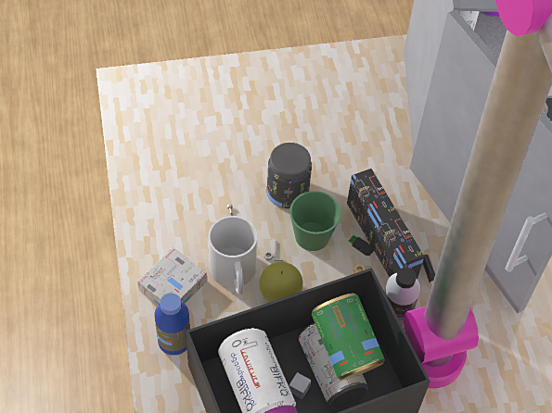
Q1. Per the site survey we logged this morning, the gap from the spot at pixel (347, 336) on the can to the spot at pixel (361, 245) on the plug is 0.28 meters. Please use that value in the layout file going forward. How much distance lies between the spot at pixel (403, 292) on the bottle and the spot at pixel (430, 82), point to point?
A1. Approx. 0.35 meters

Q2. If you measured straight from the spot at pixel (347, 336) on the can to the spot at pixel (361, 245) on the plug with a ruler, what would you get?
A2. 0.28 meters

